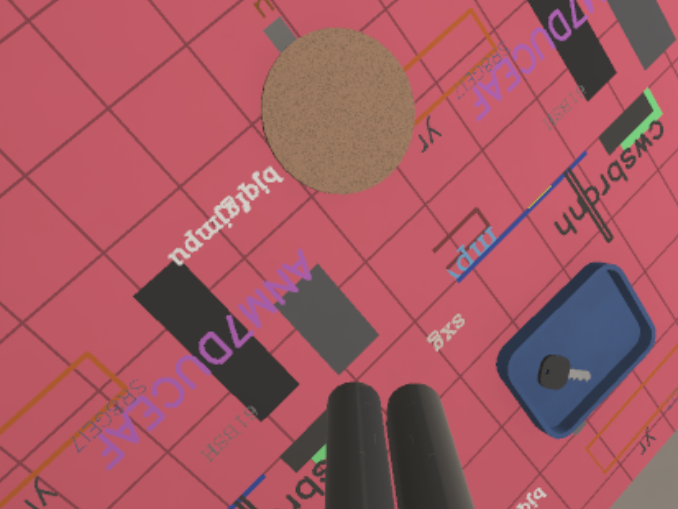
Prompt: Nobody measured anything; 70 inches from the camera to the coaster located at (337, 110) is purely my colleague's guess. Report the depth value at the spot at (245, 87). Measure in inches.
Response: 13.1 inches

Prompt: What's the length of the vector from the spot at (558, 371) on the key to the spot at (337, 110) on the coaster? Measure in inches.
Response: 10.2 inches

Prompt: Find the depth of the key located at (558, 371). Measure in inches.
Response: 17 inches

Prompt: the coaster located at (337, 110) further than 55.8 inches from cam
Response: no

